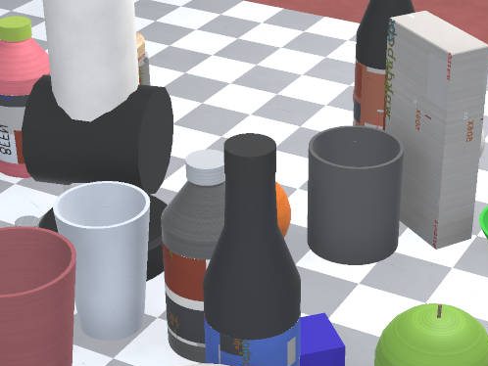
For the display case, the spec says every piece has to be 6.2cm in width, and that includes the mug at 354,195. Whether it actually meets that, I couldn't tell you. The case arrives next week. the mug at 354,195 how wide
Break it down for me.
Depth ~ 98.2 cm
Endpoints: (307, 193), (399, 197)
Size in pixels = sqrt((399 - 307)**2 + (197 - 193)**2) = 92 px
Focal length ~ 1180 px
Actual size = depth * size in pixels / focal length = 98.2 * 92 / 1180 = 7.7 cm
